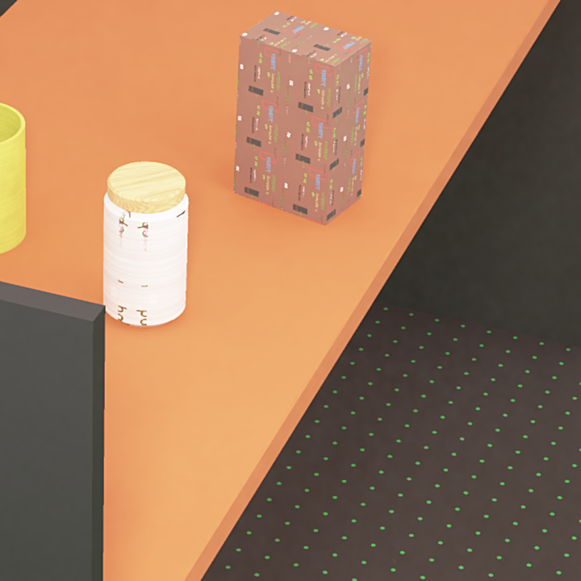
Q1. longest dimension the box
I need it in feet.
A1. 0.6 feet

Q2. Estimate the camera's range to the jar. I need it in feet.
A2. 7.3 feet

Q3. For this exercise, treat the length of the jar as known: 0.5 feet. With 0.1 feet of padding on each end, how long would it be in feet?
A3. 0.7 feet

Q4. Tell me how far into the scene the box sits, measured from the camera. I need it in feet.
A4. 8.5 feet

